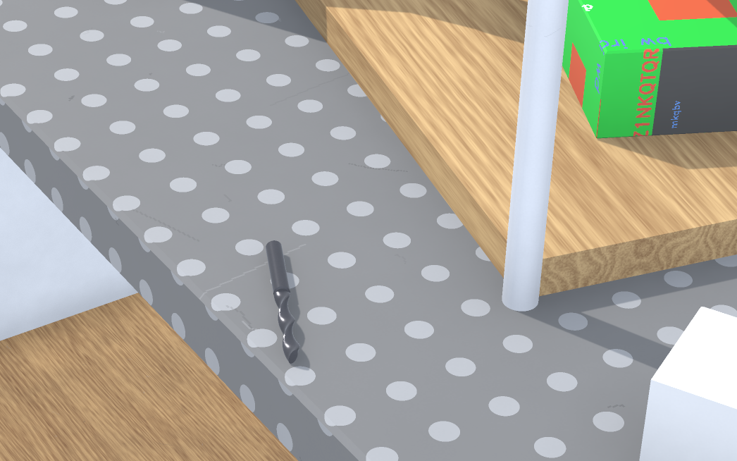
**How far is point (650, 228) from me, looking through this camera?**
714mm.

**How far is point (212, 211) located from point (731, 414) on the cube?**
232mm.

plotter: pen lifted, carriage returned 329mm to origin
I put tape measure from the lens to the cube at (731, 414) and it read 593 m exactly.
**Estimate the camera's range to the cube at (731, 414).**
It looks closer to 593mm, so I'd double-check that 593 m.

